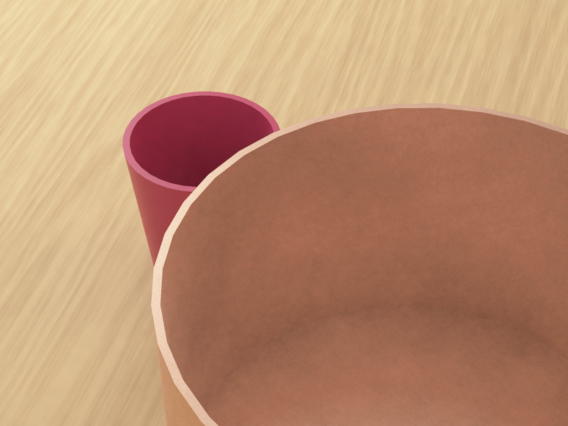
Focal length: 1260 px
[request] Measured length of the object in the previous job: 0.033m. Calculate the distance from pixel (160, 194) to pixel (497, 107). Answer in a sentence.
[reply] They're about 0.244m apart.
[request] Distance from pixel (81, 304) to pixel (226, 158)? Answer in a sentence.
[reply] That's roughly 0.094m.
